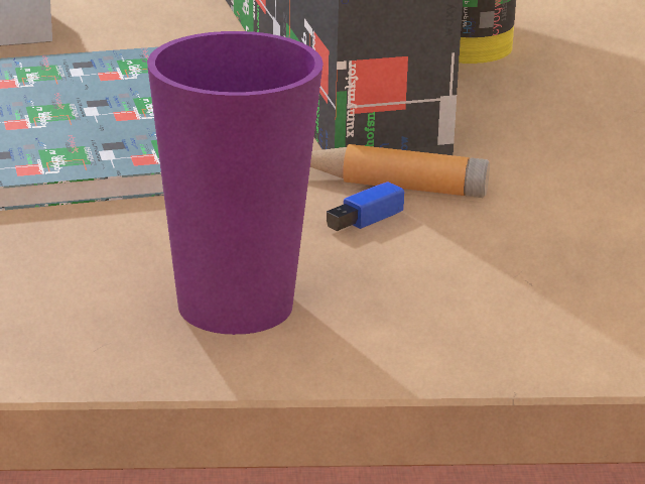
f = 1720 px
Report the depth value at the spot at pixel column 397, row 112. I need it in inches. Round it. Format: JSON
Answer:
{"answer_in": 32}
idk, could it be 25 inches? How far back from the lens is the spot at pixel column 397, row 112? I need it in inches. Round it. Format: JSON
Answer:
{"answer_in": 32}
